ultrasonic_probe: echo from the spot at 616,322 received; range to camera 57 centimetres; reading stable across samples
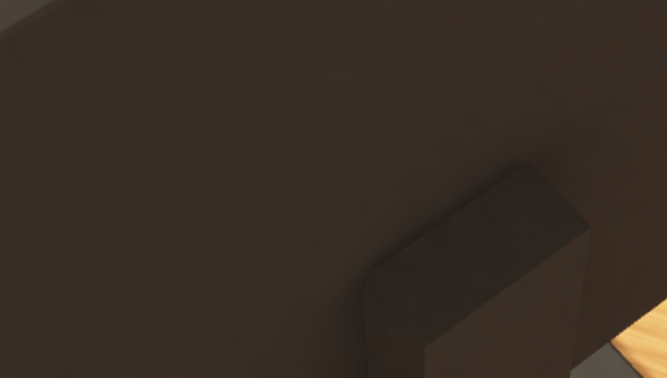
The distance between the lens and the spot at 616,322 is 57 centimetres.
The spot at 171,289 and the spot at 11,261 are 4.8 centimetres apart.
